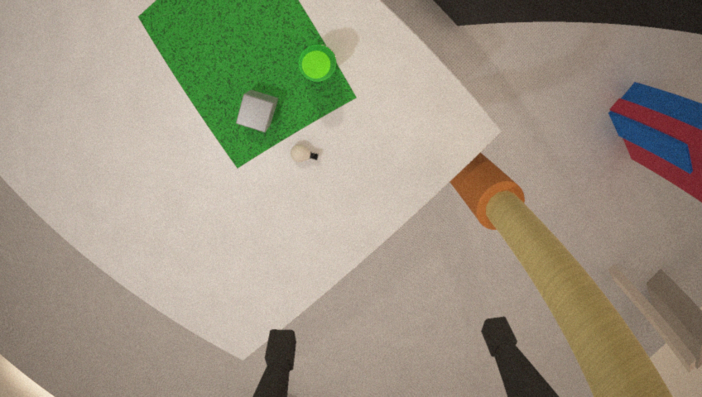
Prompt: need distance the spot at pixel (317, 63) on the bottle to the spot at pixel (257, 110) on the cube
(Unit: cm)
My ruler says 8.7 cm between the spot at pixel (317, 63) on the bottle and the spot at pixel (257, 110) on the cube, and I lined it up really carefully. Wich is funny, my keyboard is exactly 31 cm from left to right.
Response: 8.7

